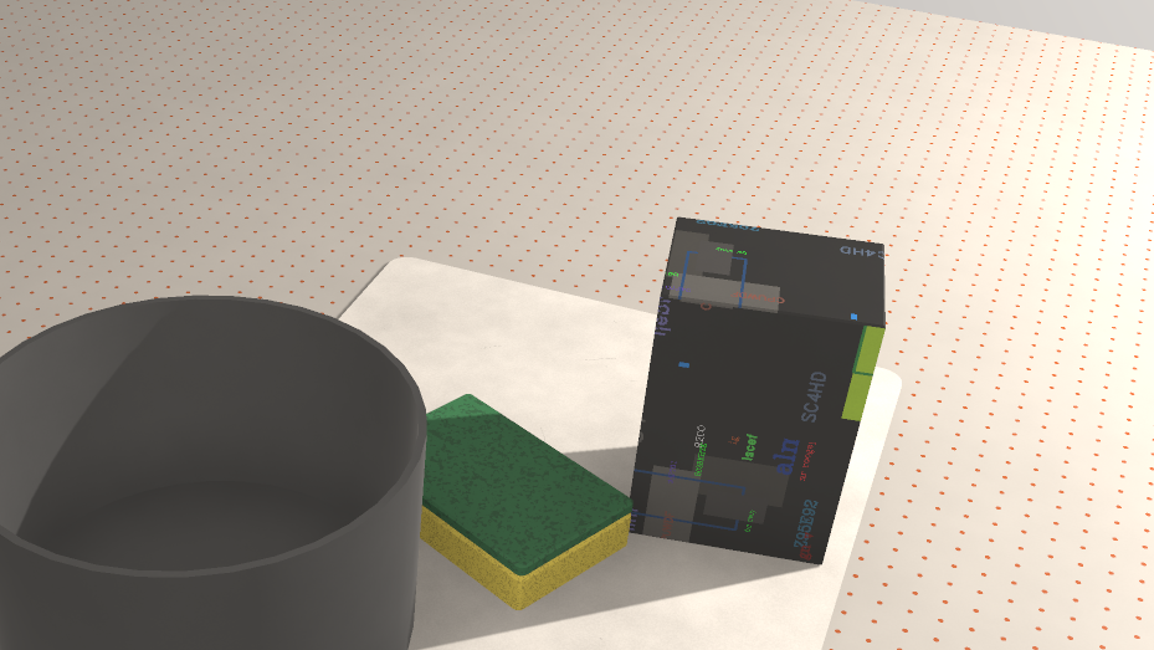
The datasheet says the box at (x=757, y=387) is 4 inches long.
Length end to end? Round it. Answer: 4 inches.
